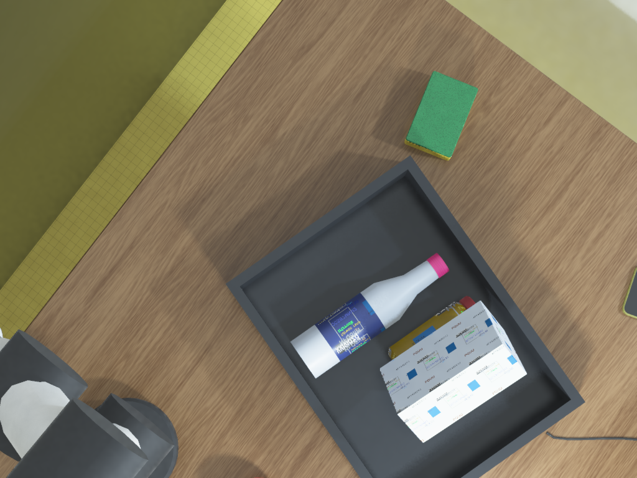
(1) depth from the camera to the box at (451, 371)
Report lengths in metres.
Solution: 1.97 meters
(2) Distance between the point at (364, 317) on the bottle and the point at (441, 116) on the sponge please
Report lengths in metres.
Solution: 0.3 meters
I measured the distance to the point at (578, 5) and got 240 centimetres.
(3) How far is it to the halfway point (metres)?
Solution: 1.2 meters
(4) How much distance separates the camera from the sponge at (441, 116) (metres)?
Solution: 2.12 meters
